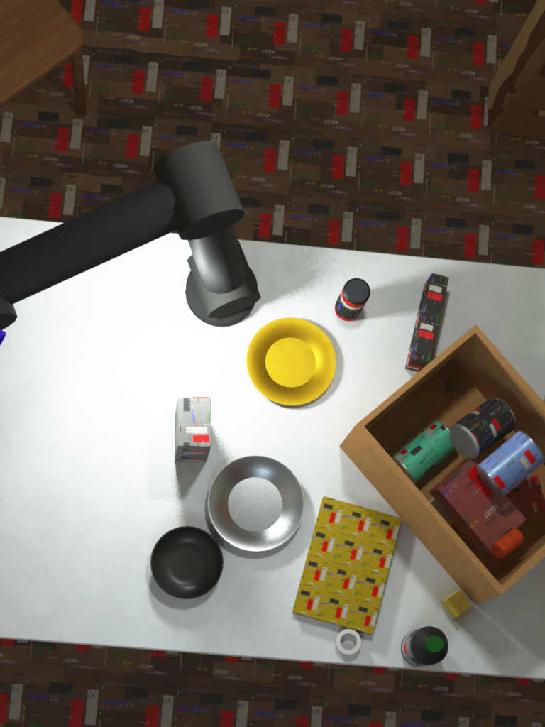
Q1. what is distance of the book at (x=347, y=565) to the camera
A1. The range from the camera to the book at (x=347, y=565) is 295cm.

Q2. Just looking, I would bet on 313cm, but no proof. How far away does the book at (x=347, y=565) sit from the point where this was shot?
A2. The depth of the book at (x=347, y=565) is 295cm.

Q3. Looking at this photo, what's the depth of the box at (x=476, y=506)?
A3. The box at (x=476, y=506) has a depth from the camera of 287cm.

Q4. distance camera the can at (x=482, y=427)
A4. The depth of the can at (x=482, y=427) is 285cm.

